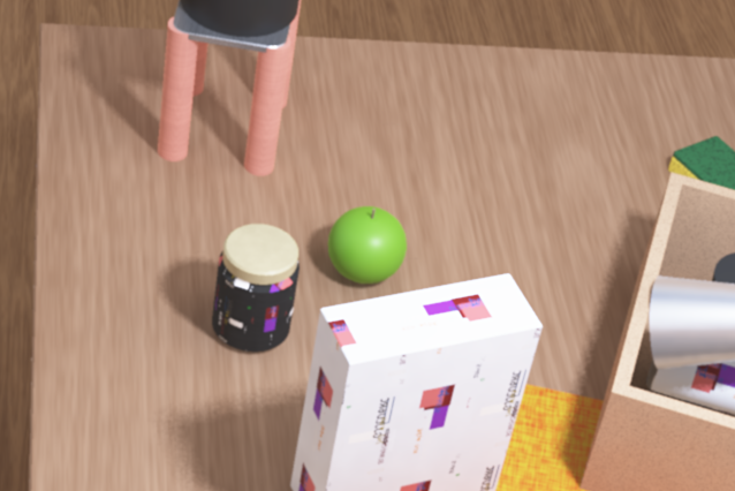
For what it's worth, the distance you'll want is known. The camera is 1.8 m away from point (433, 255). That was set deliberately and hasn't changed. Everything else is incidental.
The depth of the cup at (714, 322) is 1.6 m.
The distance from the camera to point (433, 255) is 1.8 m.
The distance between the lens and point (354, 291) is 1.7 m.
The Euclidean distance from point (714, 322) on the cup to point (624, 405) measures 0.1 m.
